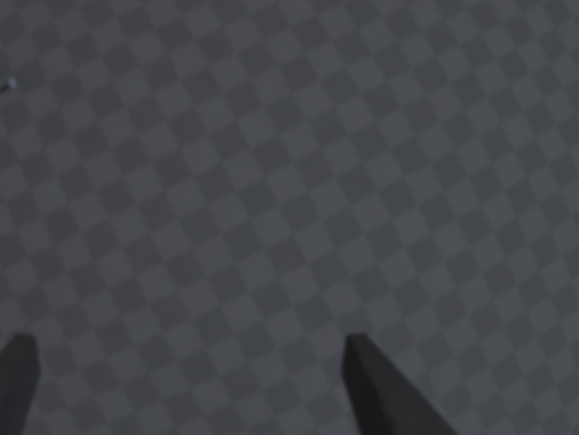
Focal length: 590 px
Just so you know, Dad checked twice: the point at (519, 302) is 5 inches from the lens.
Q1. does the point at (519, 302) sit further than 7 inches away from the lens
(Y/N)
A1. N

